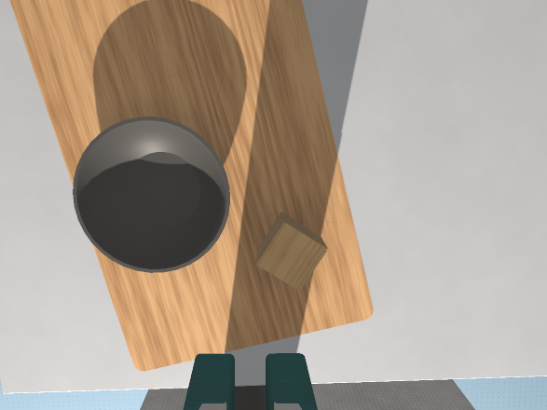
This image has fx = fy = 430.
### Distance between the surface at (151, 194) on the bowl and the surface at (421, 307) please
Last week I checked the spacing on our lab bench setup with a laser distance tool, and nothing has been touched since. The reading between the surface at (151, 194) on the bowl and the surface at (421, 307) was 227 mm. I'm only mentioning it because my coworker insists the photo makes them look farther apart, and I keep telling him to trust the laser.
227 mm

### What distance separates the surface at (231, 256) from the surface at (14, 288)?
approx. 176 mm

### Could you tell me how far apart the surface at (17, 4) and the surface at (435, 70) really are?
approx. 300 mm

